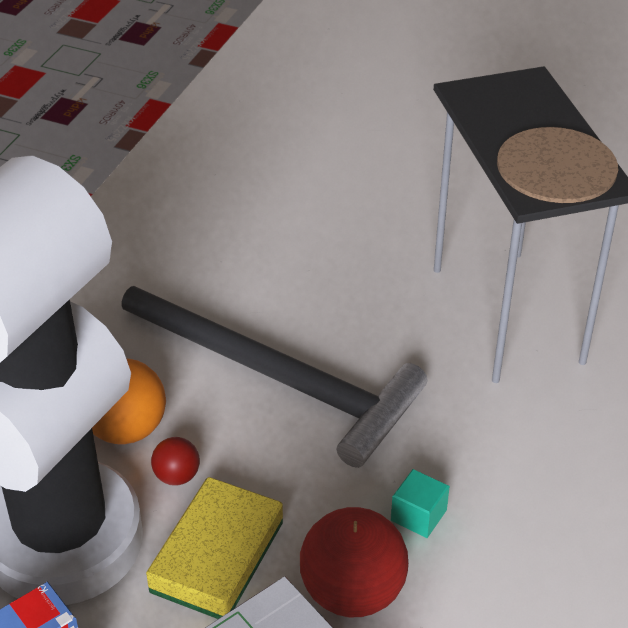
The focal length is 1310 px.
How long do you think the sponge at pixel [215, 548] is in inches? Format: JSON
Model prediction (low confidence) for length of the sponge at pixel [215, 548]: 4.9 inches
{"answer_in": 4.2}
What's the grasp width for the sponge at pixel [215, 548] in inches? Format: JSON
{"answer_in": 2.8}
